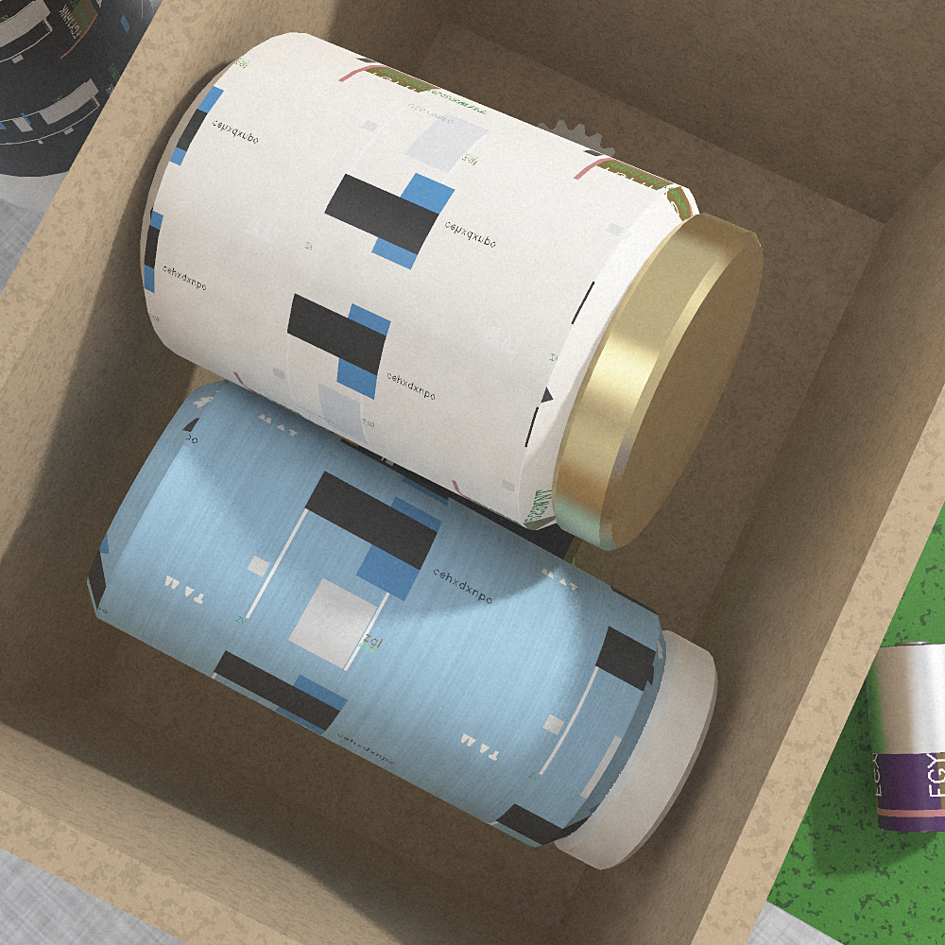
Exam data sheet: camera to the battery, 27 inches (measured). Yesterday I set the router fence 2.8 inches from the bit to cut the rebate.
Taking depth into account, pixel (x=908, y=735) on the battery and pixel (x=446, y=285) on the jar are 15 inches apart.
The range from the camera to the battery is 27 inches.
